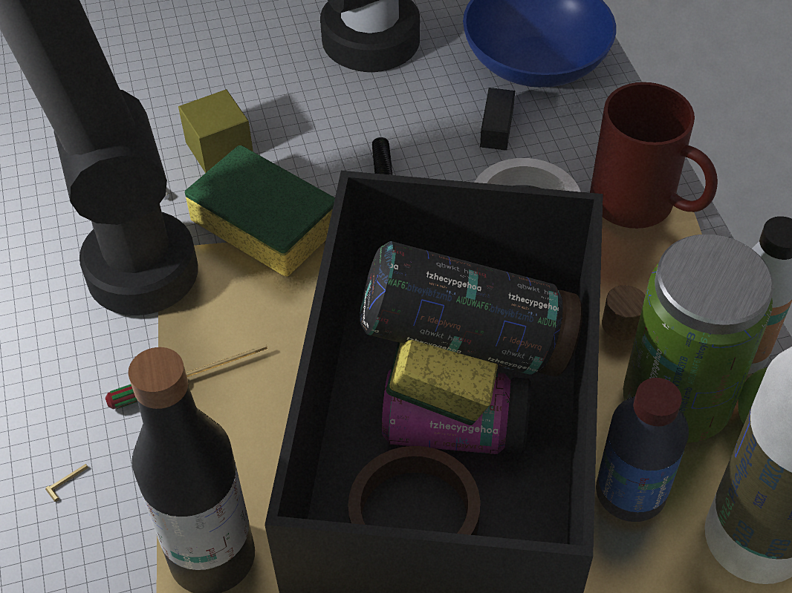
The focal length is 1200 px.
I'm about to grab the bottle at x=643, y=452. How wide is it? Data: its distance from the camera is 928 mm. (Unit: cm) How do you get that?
Distance from the camera: about 92.8 cm (as stated)
Endpoints: (606, 440), (680, 458)
Apparent size = sqrt((680 - 606)^2 + (458 - 440)^2) = 76 px
Real size = distance from the camera * apparent size / focal length = 92.8 * 76 / 1200 = 5.9 cm
